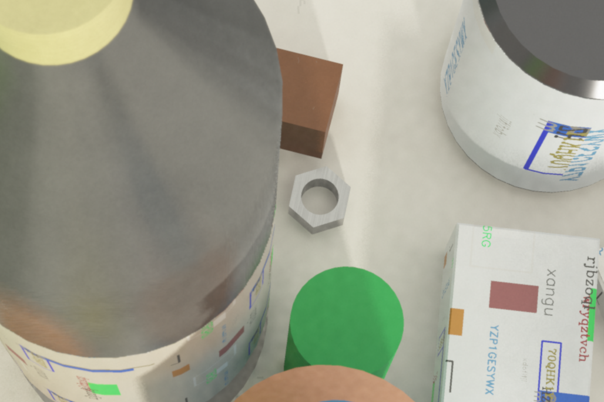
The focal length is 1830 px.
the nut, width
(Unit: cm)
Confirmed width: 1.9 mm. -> 1.9 mm can't be right. It looks like about 1.9 cm.
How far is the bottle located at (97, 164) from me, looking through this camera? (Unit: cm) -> roughly 36 cm
